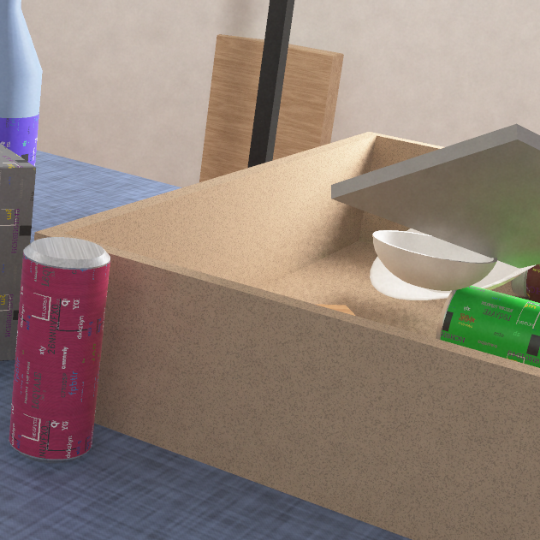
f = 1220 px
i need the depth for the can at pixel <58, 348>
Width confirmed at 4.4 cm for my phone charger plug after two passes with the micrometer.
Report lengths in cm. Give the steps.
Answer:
Real size ~ 5.2 cm
Edges: (16, 346), (100, 354)
Size in the image = sqrt((100 - 16)**2 + (354 - 346)**2) = 84 px
Depth = focal length * real size / size in the image = 1220 * 5.2 / 84 = 75.5 cm
